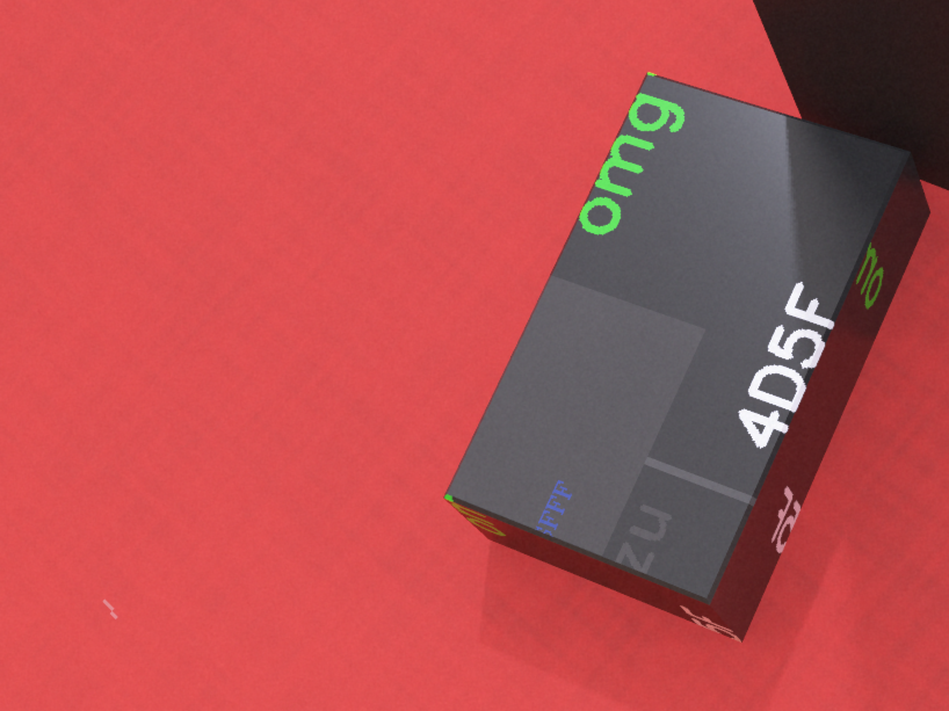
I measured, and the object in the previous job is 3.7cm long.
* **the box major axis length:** 9.8cm
